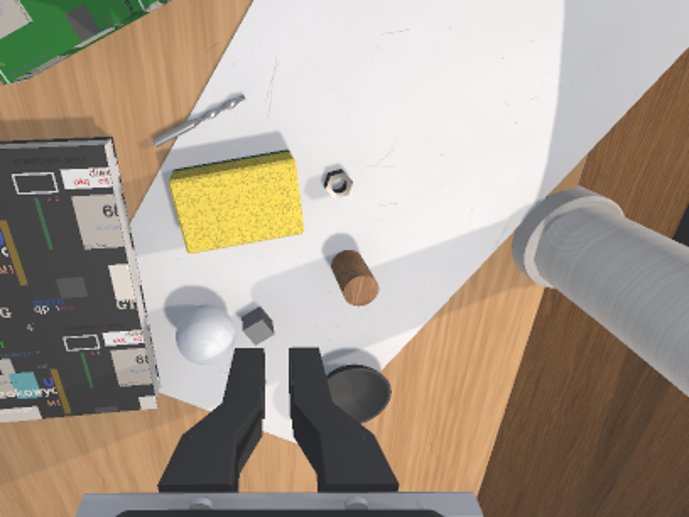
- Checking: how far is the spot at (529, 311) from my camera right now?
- Approximately 46.6 centimeters
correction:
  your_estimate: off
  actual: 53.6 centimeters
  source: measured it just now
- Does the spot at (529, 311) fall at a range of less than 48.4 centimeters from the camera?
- No
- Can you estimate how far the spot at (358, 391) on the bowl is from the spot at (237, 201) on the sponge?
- Approximately 29.7 centimeters
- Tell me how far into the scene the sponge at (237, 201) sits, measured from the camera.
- Approximately 34.1 centimeters
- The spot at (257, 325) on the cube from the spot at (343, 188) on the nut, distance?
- Approximately 16 centimeters
